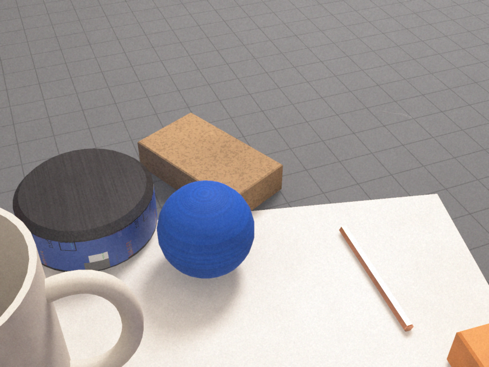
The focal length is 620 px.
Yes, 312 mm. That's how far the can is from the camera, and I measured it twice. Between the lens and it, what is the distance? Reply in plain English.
The distance between the lens and the can is 312 mm.

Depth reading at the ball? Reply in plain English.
Measured from the camera, the ball is 285 mm away.

